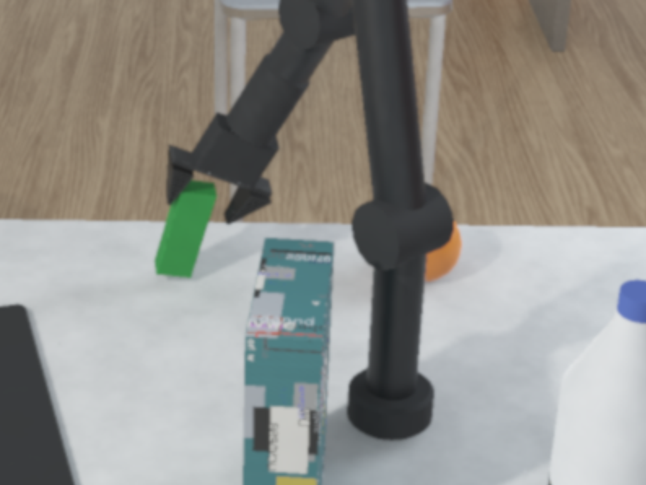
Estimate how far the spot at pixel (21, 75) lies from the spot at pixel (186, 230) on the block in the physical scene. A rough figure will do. 2.22 meters
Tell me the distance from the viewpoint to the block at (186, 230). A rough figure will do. 1.54 meters
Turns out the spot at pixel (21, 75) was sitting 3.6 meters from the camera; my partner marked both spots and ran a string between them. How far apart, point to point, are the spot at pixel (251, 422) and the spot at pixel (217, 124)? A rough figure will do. 0.4 meters
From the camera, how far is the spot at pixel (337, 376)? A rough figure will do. 1.43 meters
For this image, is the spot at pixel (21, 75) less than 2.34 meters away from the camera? no
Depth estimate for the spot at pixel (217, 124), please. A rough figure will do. 1.45 meters
